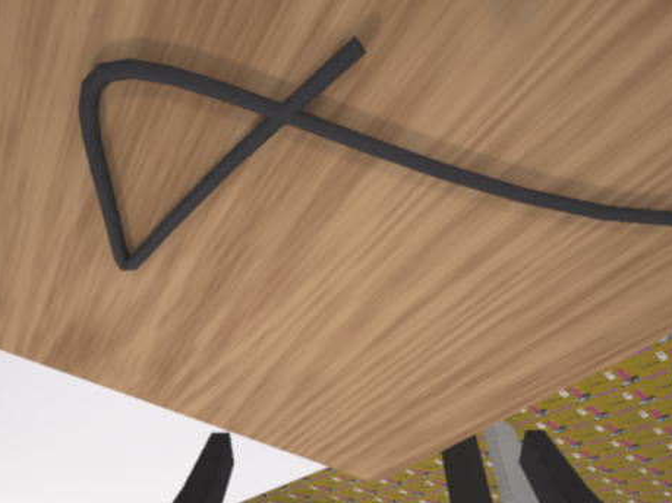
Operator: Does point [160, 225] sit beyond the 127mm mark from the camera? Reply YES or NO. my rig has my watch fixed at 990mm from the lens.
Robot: YES.
